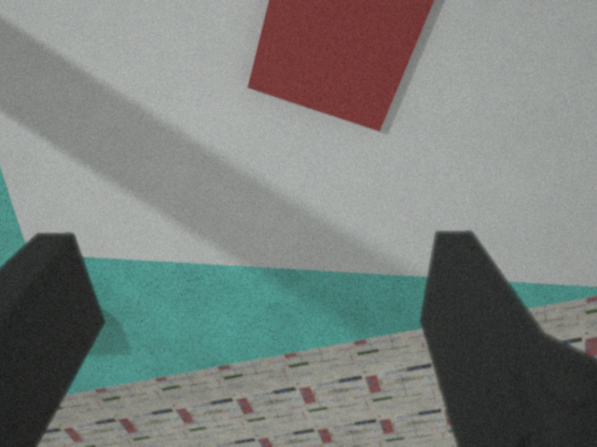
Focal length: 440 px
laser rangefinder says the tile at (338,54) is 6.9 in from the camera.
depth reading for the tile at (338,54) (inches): 6.9
